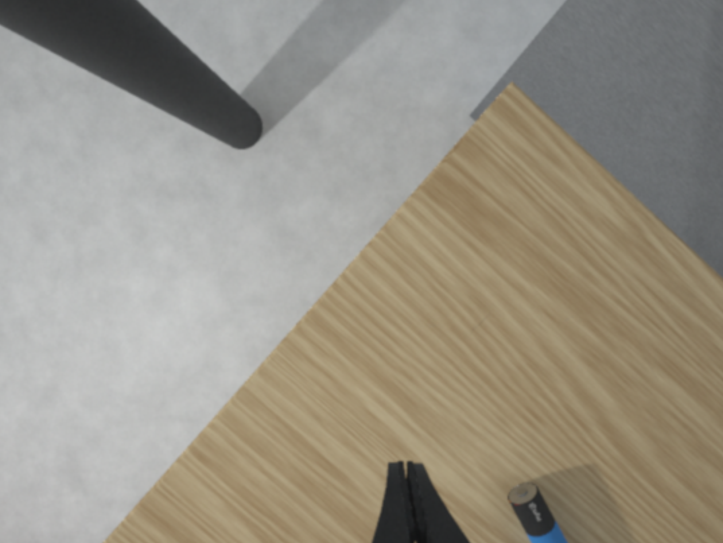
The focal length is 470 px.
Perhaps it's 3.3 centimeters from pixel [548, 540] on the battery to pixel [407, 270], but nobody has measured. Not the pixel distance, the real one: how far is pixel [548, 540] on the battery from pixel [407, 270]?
The segment joining pixel [548, 540] on the battery and pixel [407, 270] has a length of 16.9 centimeters.
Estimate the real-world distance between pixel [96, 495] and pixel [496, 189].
The segment joining pixel [96, 495] and pixel [496, 189] has a length of 119.8 centimeters.
